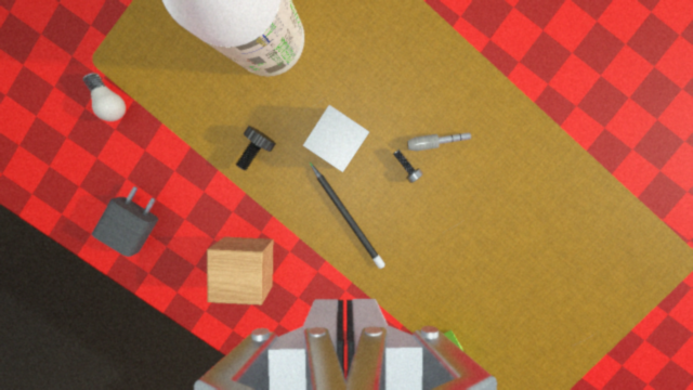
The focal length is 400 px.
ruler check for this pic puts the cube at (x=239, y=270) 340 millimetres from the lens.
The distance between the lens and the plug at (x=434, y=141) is 356 millimetres.
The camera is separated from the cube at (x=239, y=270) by 340 millimetres.
